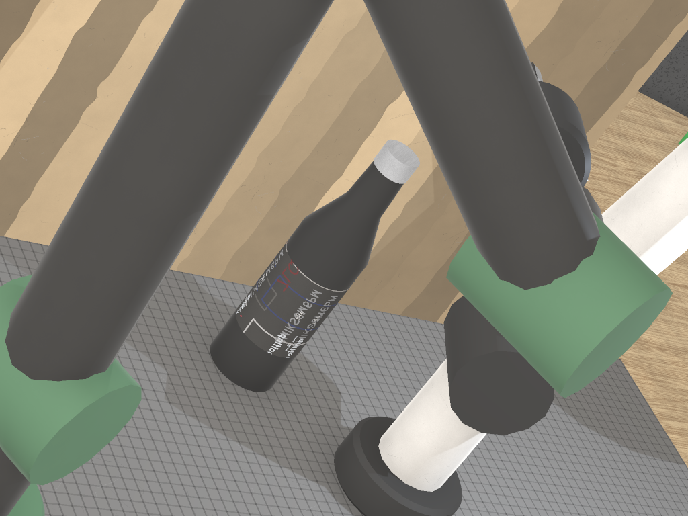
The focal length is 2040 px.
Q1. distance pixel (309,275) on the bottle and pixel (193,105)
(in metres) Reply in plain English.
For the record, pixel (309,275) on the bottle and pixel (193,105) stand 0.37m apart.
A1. The segment joining pixel (309,275) on the bottle and pixel (193,105) has a length of 0.37m.

